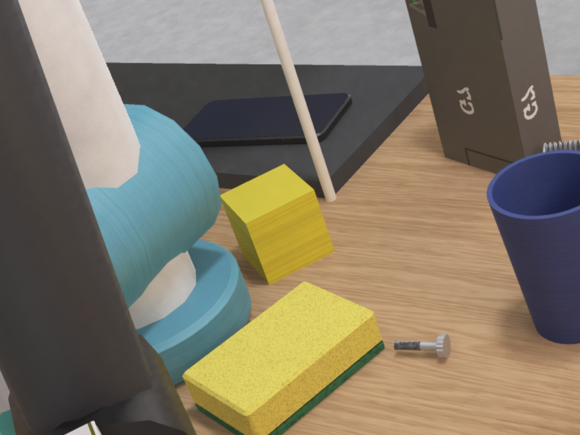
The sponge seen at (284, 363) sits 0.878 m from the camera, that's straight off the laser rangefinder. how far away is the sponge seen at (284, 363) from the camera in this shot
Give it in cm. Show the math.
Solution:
Depth ≈ 87.8 cm, as given
Answer: 87.8 cm
